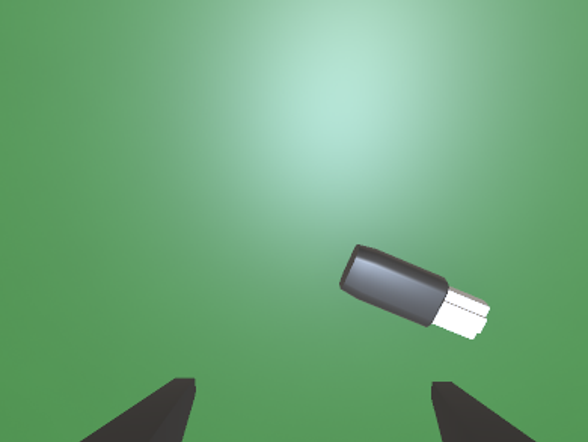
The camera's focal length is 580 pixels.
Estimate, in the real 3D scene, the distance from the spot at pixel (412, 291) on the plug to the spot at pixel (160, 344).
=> Around 84 mm.
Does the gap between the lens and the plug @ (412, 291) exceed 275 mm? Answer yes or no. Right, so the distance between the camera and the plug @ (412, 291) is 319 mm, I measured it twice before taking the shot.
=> Yes.
